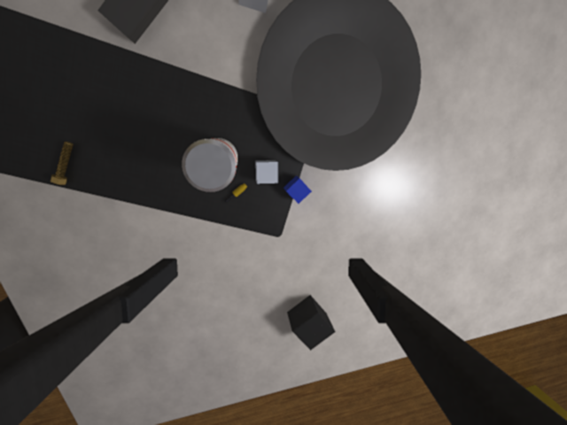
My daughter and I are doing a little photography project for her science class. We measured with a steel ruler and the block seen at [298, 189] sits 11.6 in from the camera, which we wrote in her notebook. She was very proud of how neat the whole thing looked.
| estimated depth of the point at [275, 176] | 11.2 in. |
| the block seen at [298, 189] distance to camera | 11.6 in. |
